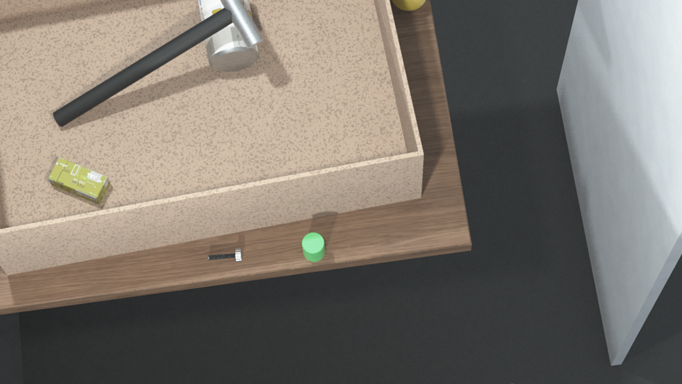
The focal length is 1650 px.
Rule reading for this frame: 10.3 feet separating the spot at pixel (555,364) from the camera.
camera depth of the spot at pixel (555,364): 10.3 feet
